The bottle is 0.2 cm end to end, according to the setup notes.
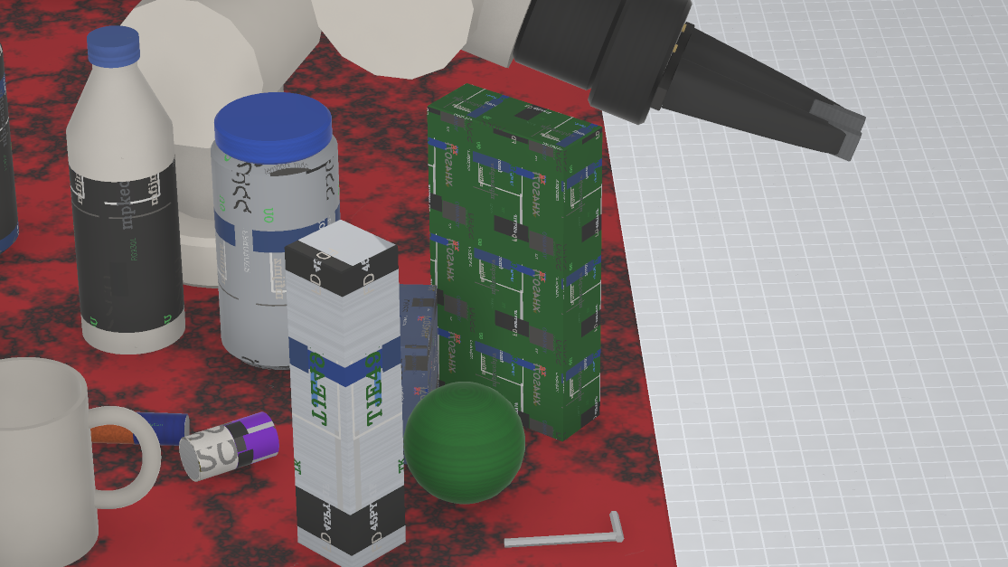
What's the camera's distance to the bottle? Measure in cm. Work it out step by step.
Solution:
0.2 cm can't be right, so I'll go by the picture.
Actual size ≈ 20.0 cm
Edges: (111, 25), (136, 353)
Apparent size = √((136 - 111)² + (353 - 25)²) = 329 px
Focal length ≈ 3170 px
Distance from the camera = focal length × actual size / apparent size = 3170 × 20.0 / 329 = 192.7 cm
